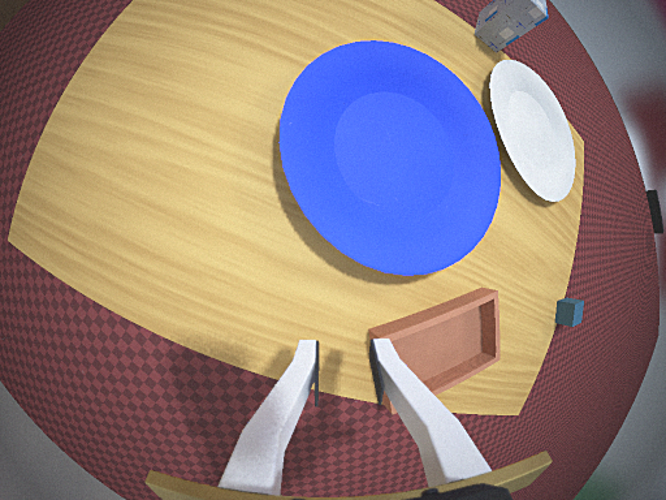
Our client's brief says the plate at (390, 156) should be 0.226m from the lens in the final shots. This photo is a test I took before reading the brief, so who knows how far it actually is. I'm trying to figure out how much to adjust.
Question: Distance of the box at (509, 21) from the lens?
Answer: I'd say 0.185m.

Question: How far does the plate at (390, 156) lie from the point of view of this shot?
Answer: 0.2m or so.

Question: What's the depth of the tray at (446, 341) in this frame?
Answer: Looks like 0.219m.

